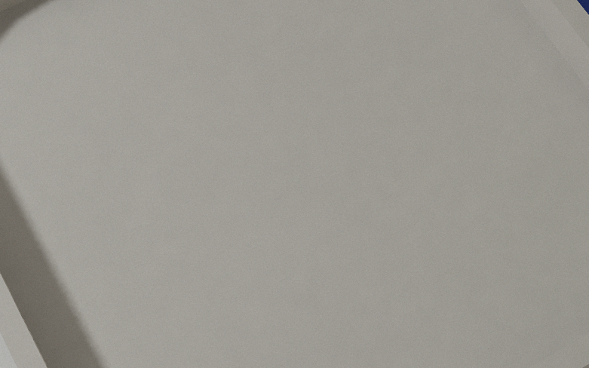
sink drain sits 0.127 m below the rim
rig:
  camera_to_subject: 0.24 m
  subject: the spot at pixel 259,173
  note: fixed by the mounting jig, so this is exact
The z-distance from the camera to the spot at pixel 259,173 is 0.24 m.
